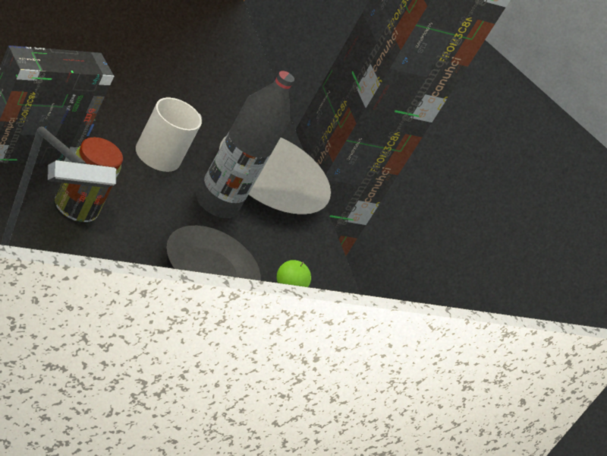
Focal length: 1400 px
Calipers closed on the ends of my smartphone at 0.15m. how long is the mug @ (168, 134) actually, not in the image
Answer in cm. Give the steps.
Depth ≈ 266.1 cm
Opposite edges: (152, 167), (184, 102)
Apparent size = √((184 - 152)² + (167 - 102)²) = 72 px
Physical size = depth · apparent size / focal length = 266.1 · 72 / 1400 = 13.7 cm
